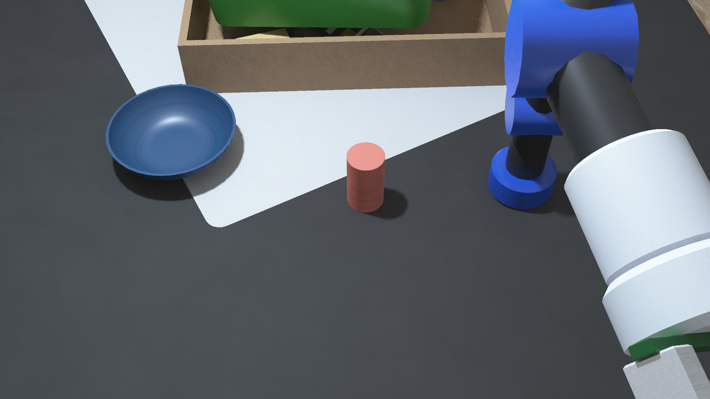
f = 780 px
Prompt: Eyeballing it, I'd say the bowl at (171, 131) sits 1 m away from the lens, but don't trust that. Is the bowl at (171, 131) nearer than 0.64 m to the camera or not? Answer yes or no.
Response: No

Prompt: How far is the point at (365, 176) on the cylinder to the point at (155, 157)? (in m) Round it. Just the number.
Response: 0.25

